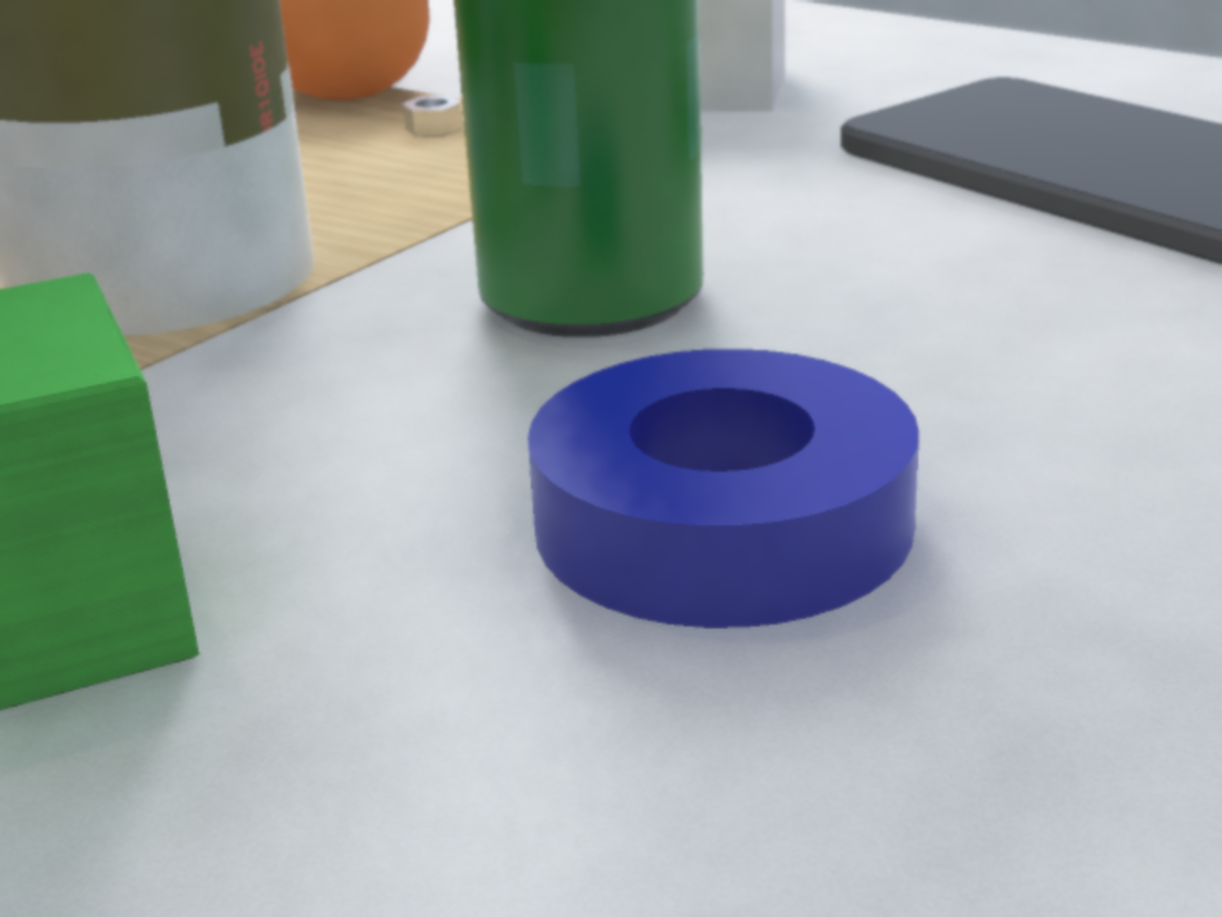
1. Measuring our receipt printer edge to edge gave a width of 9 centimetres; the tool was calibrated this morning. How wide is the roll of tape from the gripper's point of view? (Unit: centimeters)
6 centimetres
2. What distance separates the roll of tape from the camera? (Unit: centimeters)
25 centimetres
